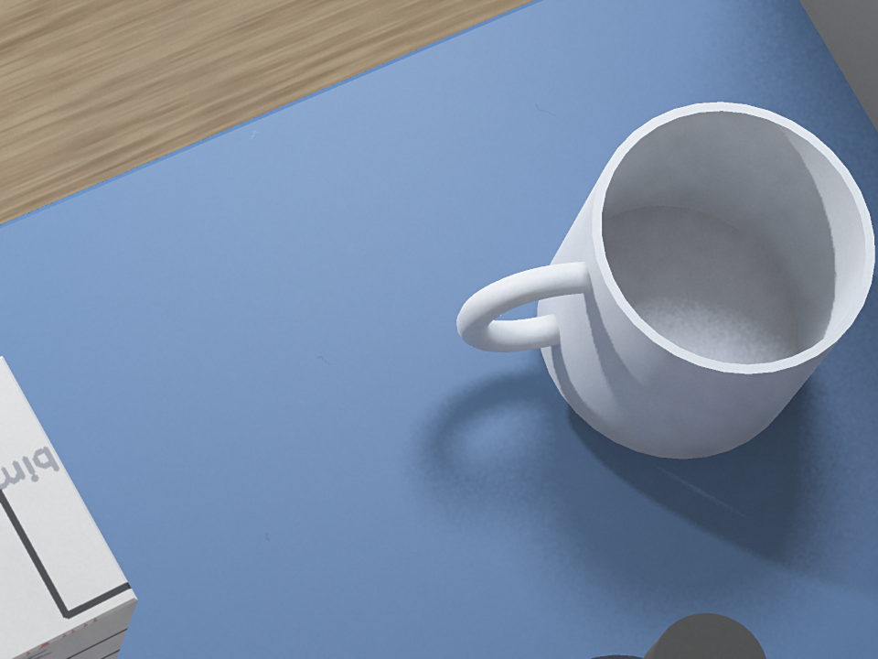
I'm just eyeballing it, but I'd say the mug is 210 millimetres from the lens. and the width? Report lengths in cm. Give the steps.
Depth ≈ 112.4 cm
Edge pixels: (573, 408), (828, 148)
Apparent span = √((828 - 573)² + (408 - 148)²) = 364 px
Focal length ≈ 3550 px
Actual span = depth × apparent span / focal length = 112.4 × 364 / 3550 = 11.5 cm
